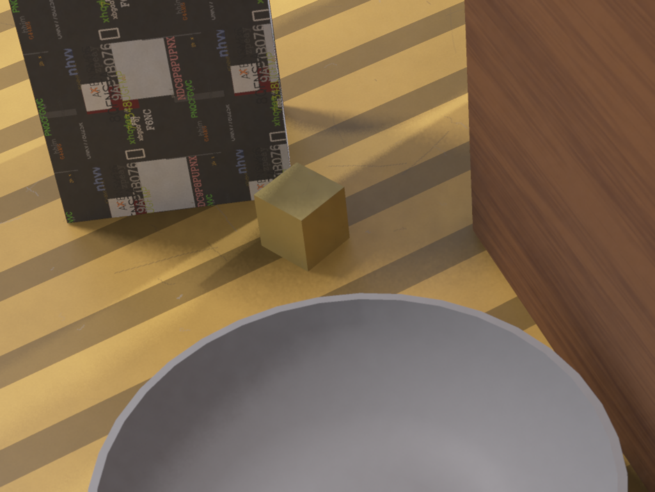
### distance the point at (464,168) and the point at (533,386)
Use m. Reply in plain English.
Around 0.155 m.

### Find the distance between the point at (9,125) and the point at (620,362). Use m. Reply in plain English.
0.323 m or so.

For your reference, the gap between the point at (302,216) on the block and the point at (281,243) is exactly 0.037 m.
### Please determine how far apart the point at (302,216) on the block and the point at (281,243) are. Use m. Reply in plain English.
It comes to 0.037 m.

